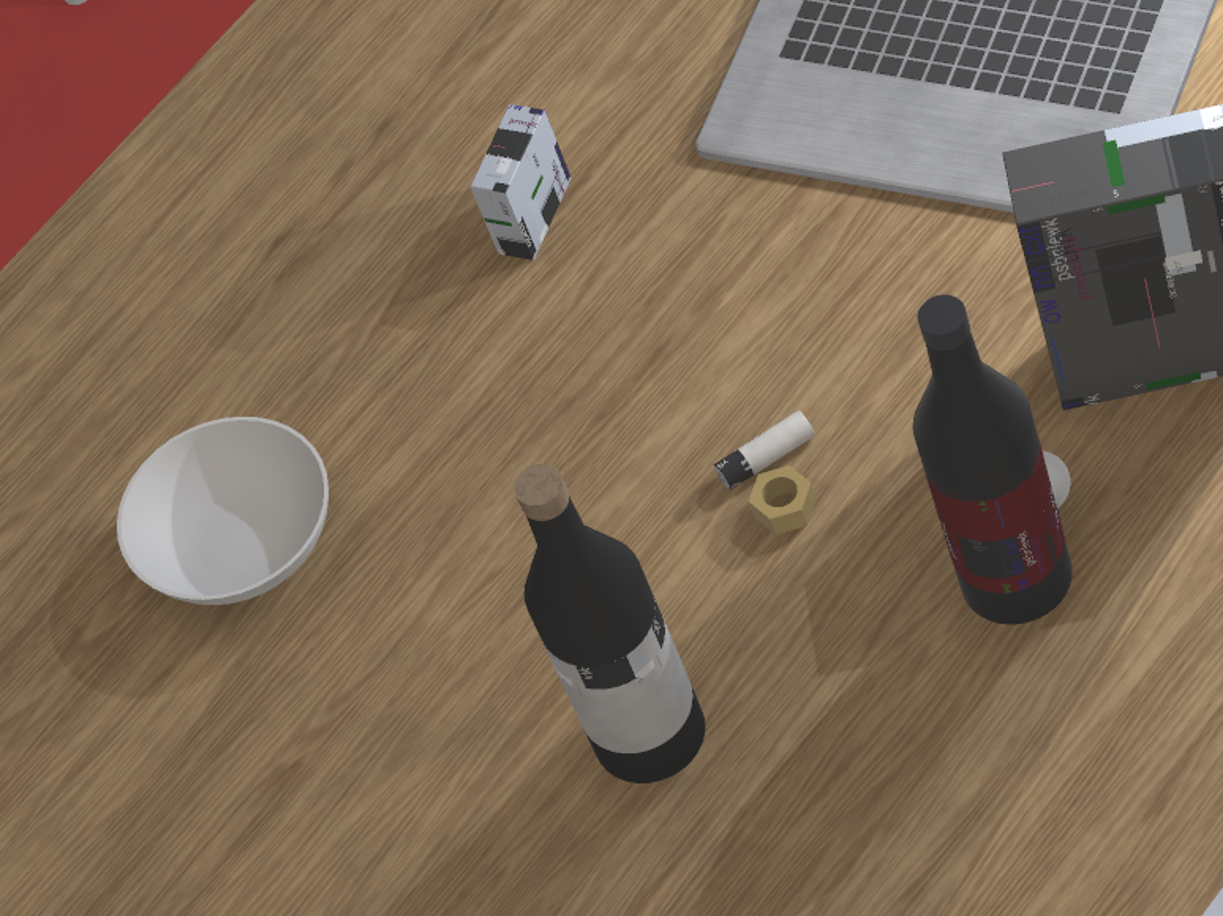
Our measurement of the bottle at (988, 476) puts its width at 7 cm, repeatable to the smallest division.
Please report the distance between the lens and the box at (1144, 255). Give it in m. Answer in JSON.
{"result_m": 2.66}
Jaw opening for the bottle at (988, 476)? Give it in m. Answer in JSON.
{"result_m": 0.07}
